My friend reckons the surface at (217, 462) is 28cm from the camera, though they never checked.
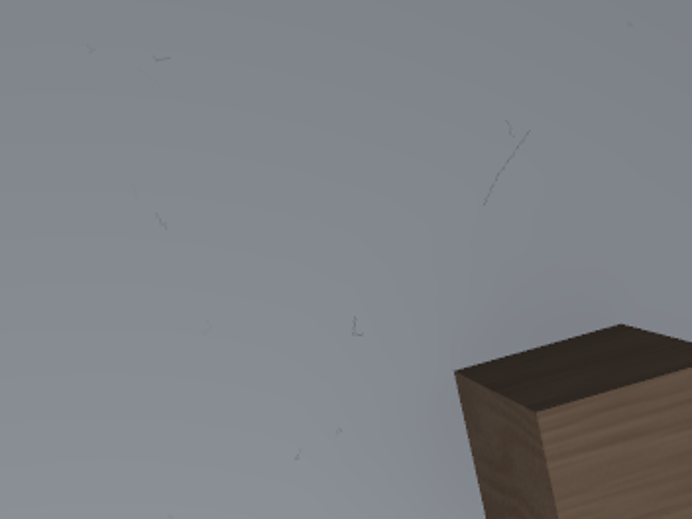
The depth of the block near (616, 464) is 19cm.
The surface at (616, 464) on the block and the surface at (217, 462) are 8cm apart.
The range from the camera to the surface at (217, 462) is 21cm.
